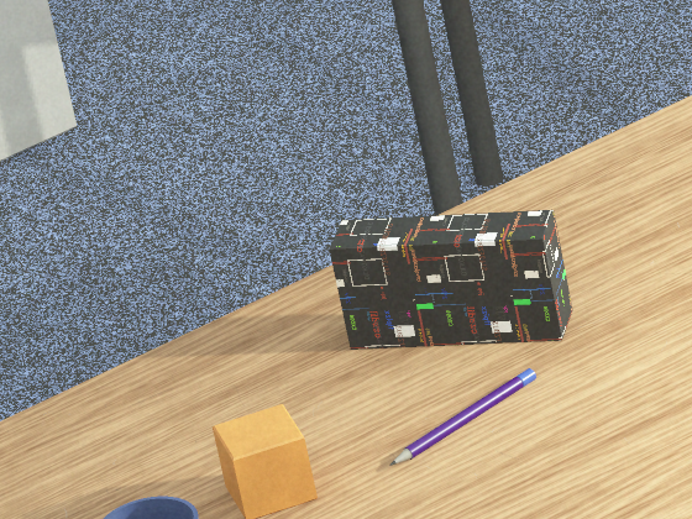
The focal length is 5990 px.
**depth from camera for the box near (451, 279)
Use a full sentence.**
In camera coordinates, the box near (451, 279) has a depth of 4.36 m.

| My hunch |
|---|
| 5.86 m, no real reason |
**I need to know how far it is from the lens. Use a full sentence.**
The z-distance from the camera to the box near (451, 279) is 4.36 m.

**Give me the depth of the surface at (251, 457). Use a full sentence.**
Along the camera's viewing axis, the surface at (251, 457) is 4.2 m out.

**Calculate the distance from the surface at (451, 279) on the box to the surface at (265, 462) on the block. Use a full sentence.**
Going straight from the surface at (451, 279) on the box to the surface at (265, 462) on the block covers 0.24 m.

